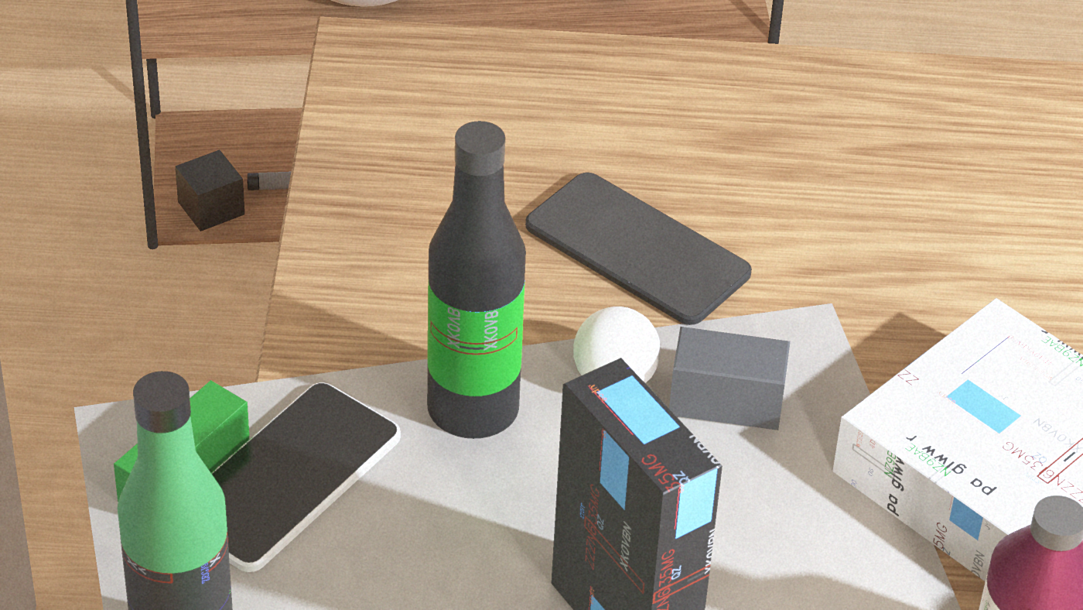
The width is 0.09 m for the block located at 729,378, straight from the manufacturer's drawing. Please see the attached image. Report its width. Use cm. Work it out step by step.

Actual size ≈ 9.0 cm (from the question)
So the width is 9.0 cm.
